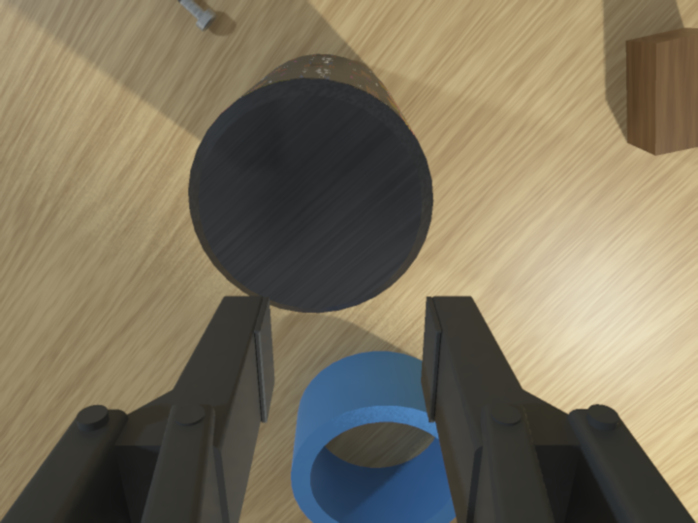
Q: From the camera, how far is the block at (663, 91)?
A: 23.4 cm
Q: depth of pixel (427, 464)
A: 33.5 cm
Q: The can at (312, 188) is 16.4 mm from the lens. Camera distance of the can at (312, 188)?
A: That 16.4 mm doesn't fit this picture. I'd estimate 16.4 cm.
